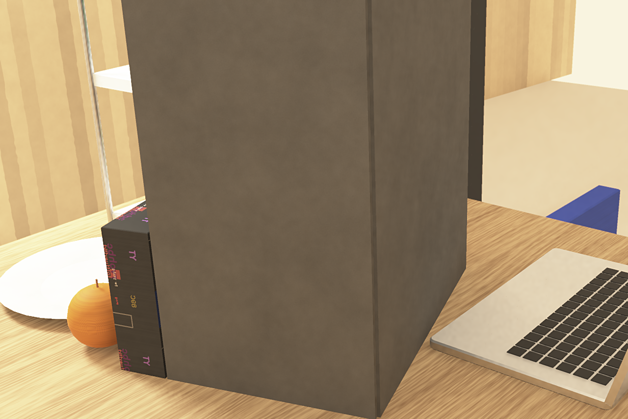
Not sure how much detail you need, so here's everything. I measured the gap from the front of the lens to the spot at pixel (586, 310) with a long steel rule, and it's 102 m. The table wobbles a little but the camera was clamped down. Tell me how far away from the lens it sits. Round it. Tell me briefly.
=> About 102 cm, going by the photo. Is 102 m a typo?
